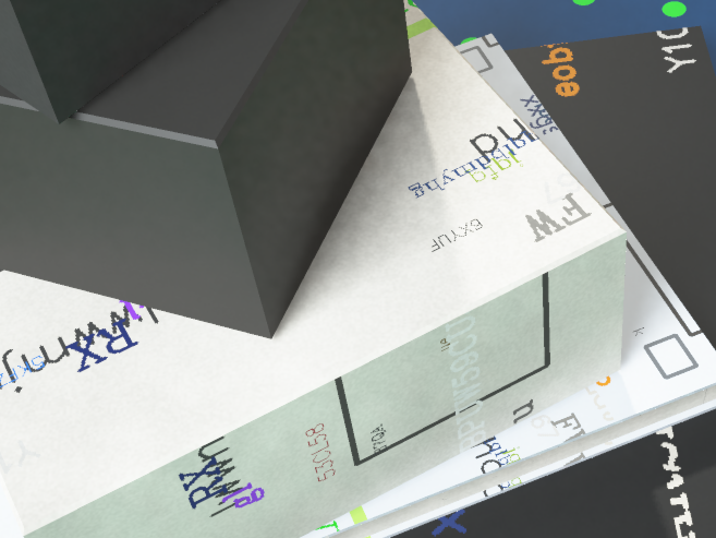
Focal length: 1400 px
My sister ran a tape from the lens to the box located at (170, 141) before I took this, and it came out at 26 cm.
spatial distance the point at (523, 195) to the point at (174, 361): 8.7 cm
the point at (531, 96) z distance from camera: 41.6 cm
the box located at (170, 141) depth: 26 cm
